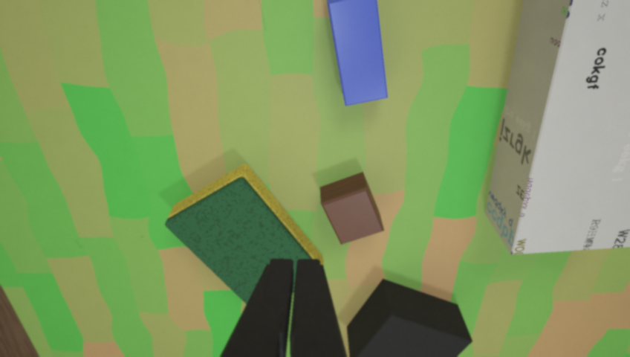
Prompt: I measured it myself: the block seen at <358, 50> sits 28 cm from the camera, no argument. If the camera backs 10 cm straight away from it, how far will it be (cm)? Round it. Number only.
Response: 38

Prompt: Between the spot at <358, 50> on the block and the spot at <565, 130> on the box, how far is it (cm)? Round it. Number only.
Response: 15

